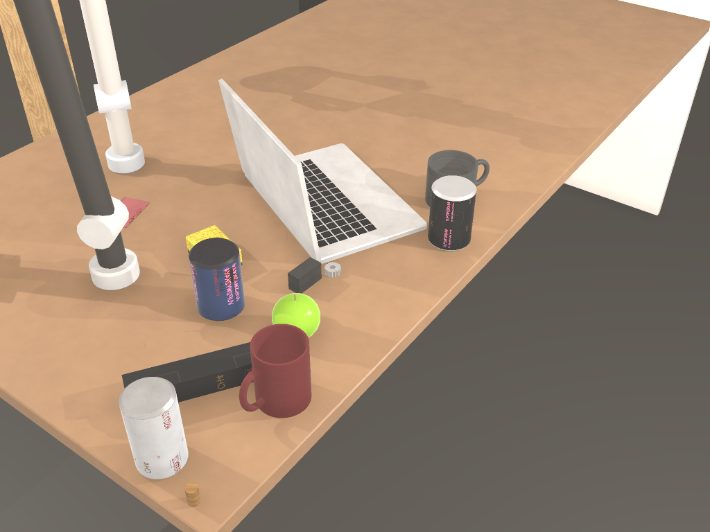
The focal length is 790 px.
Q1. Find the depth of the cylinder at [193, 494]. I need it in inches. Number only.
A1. 36.8

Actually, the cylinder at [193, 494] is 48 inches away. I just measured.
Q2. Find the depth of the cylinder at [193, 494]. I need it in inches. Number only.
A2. 48

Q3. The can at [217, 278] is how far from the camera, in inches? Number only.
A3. 59

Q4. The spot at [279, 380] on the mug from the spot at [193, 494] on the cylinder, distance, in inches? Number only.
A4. 8.9

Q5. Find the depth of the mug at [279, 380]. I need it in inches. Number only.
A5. 52

